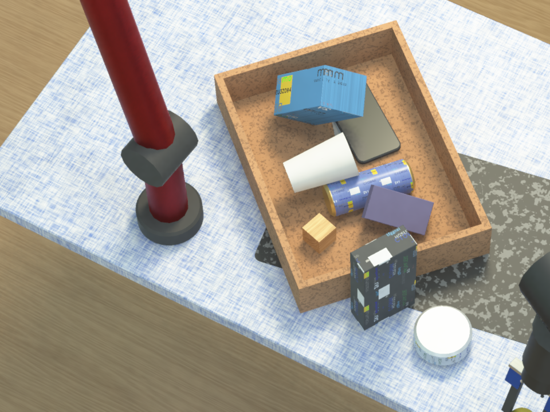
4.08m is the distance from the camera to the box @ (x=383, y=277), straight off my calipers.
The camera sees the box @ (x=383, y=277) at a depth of 4.08m.
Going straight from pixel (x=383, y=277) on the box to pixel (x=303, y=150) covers 0.47m.
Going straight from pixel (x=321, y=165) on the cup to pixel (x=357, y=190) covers 0.1m.
